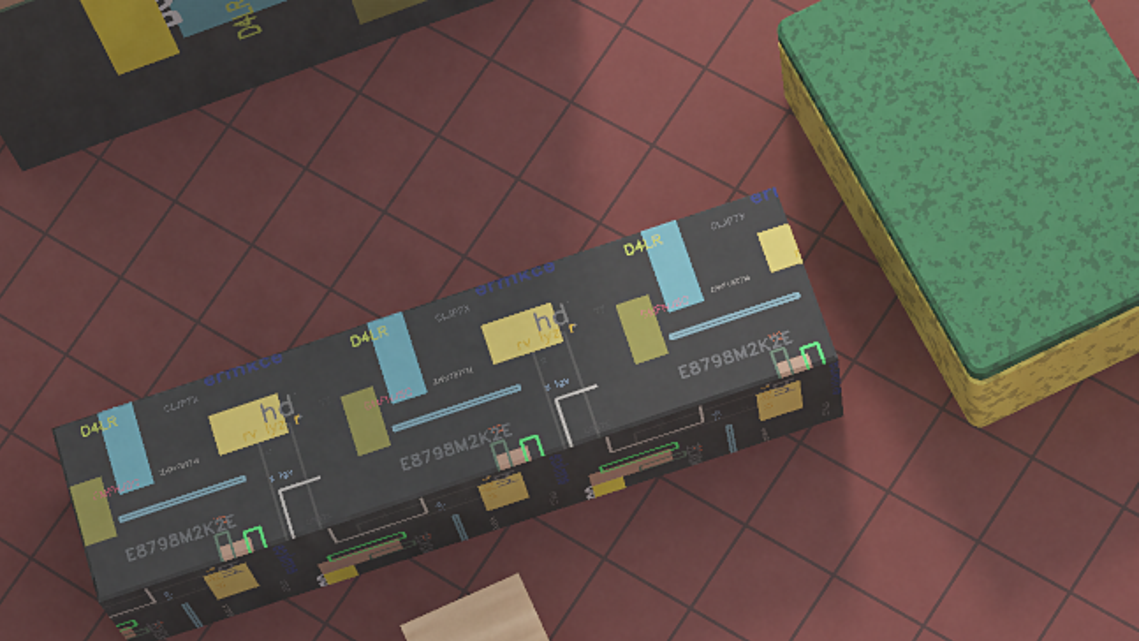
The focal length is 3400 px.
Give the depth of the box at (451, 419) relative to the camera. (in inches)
The distance between the lens and the box at (451, 419) is 31.9 inches.
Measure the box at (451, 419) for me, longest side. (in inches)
The longest visible dimension of the box at (451, 419) is 7.2 inches.
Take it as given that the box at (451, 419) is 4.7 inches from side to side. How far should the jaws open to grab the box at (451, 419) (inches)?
Measured across, the box at (451, 419) comes to 4.7 inches.
